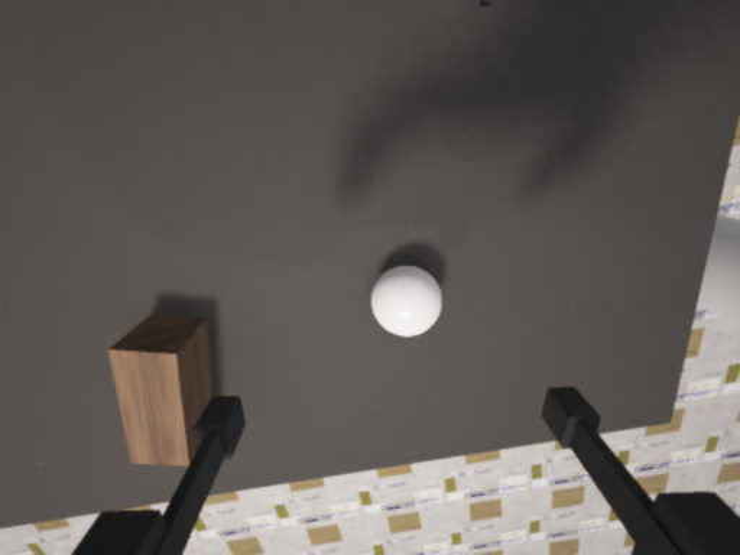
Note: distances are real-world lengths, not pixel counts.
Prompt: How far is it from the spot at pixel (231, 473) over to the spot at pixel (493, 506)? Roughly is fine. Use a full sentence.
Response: Measured point to point, the spot at pixel (231, 473) and the spot at pixel (493, 506) are 1.64 meters apart.

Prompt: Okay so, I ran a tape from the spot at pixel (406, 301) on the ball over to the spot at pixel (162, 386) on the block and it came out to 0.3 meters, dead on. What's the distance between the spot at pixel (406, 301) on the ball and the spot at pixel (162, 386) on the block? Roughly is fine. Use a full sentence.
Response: The direct distance between the spot at pixel (406, 301) on the ball and the spot at pixel (162, 386) on the block works out to 0.3 meters.

